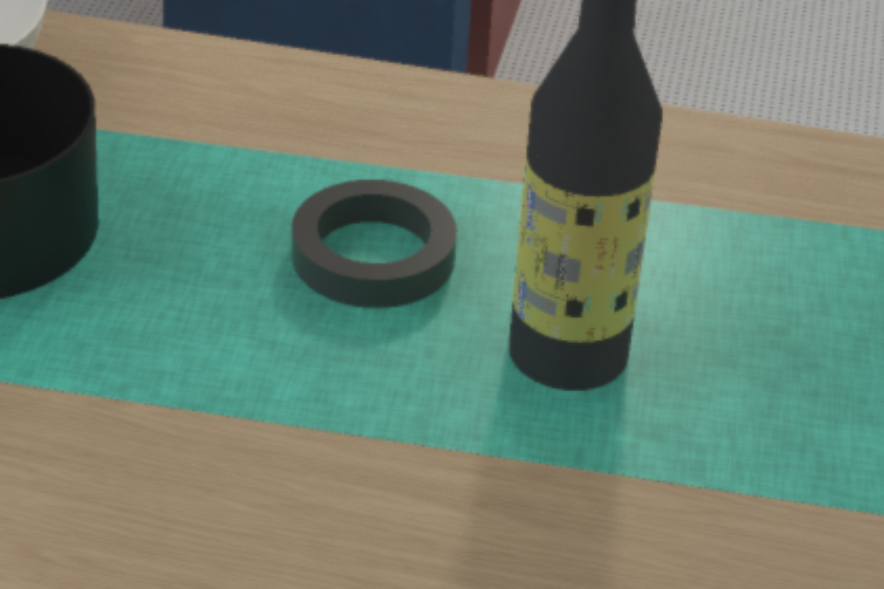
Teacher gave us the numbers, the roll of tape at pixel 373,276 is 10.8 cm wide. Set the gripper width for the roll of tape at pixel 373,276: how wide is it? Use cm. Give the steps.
True size = 10.8 cm, as given
So the width is 10.8 cm.
